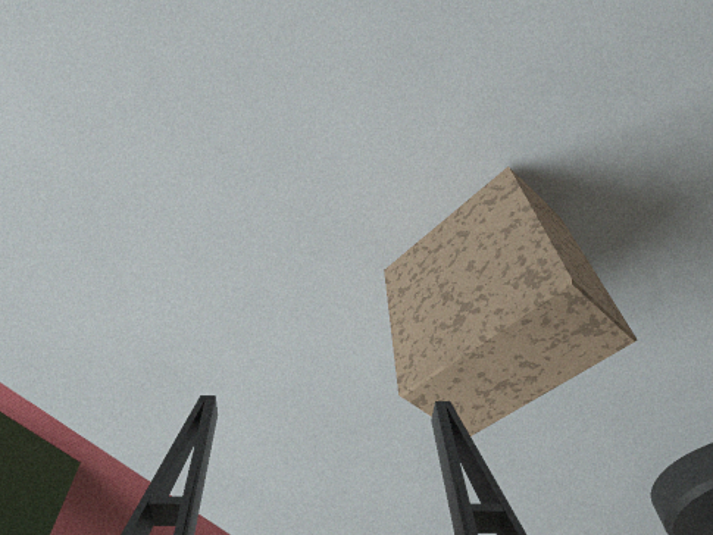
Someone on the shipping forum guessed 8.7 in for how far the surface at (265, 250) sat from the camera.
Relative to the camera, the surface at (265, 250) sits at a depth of 8.8 in.
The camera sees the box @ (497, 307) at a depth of 6.5 in.
